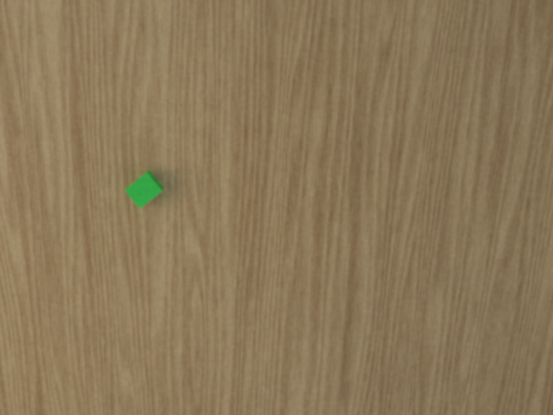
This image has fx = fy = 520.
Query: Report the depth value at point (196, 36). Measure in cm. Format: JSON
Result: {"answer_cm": 36}
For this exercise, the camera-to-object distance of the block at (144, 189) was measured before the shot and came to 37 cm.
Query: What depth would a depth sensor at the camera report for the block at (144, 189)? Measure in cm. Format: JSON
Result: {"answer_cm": 37}
